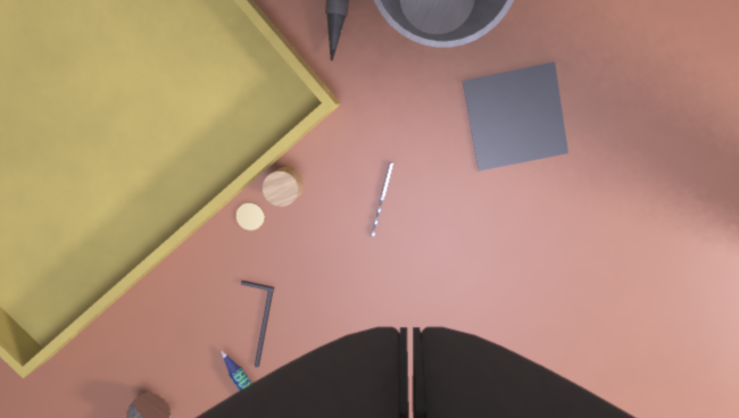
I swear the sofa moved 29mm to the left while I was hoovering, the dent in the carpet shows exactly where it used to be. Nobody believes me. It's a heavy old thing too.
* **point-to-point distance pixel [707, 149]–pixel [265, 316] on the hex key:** 335mm
